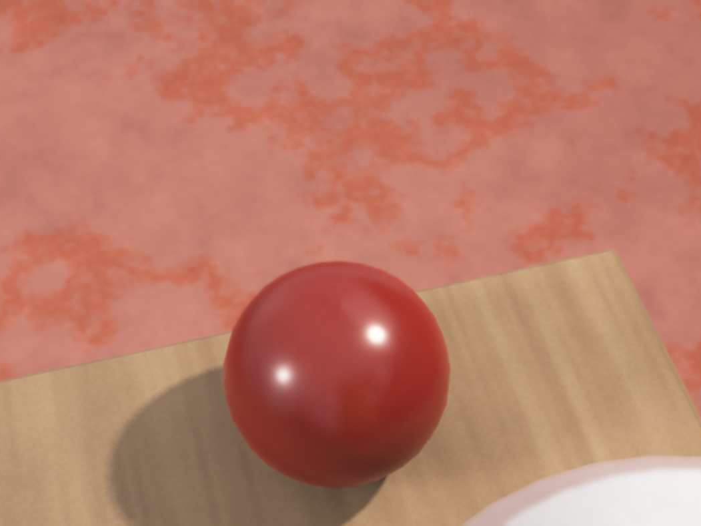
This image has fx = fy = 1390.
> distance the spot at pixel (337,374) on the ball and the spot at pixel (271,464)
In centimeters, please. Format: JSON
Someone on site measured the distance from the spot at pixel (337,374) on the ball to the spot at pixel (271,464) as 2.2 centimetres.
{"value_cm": 2.2}
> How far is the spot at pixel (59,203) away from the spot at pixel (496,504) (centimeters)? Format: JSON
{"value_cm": 107.7}
